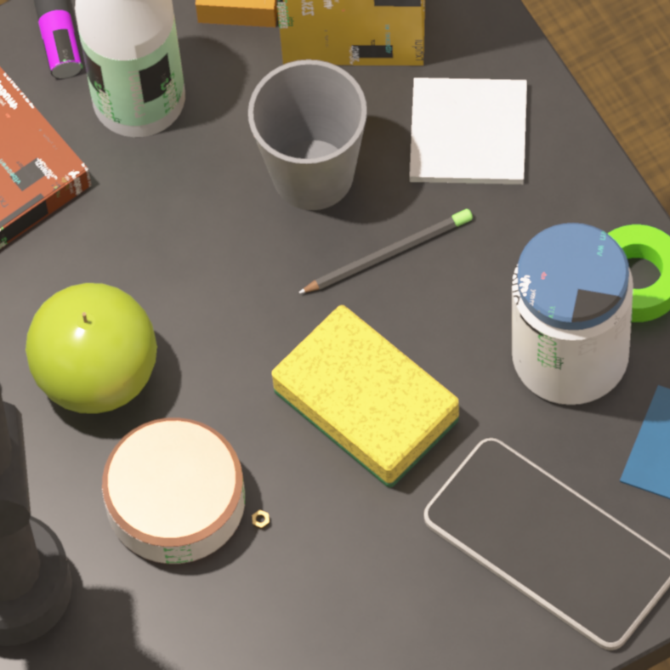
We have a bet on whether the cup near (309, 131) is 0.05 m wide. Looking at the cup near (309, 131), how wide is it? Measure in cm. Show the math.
Depth ≈ 246.7 cm
Edge pixels: (261, 154), (366, 111)
Apparent size = sqrt((366 - 261)^2 + (154 - 111)^2) = 113 px
Focal length ≈ 4010 px
Real size = depth * apparent size / focal length = 246.7 * 113 / 4010 = 7.0 cm
